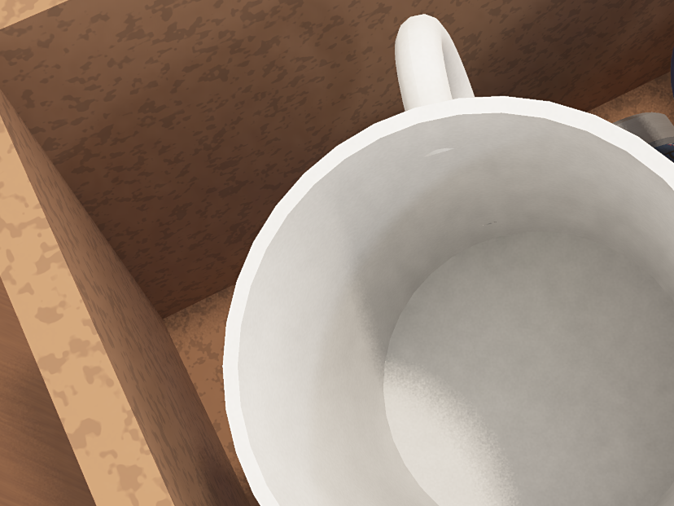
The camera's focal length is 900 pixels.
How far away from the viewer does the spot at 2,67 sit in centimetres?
About 19.8 cm.
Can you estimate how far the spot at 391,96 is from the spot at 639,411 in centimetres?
About 13.3 cm.
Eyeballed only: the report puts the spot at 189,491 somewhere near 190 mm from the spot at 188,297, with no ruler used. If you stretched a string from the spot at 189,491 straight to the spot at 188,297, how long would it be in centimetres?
Just about 20.2 cm.
